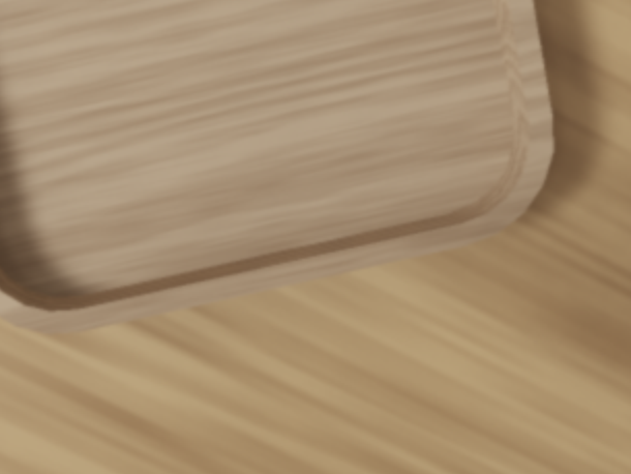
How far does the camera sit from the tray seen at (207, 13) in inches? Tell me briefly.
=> Its depth is about 8 inches.
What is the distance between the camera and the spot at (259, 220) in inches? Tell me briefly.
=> Somewhere near 8.4 inches.
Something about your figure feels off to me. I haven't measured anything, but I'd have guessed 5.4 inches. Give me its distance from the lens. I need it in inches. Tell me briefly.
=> Somewhere near 8.4 inches.
